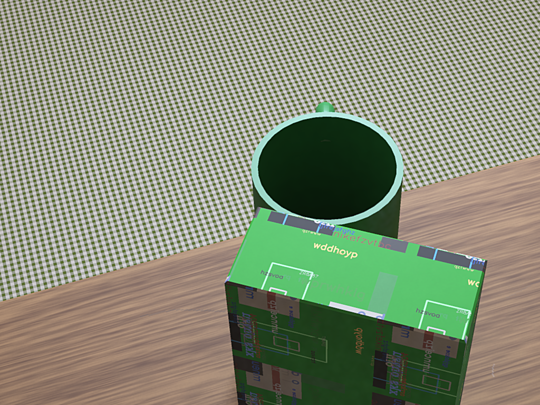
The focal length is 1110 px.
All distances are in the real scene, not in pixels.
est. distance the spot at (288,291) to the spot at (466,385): 20.1 centimeters
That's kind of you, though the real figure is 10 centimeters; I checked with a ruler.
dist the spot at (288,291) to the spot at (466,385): 10 centimeters
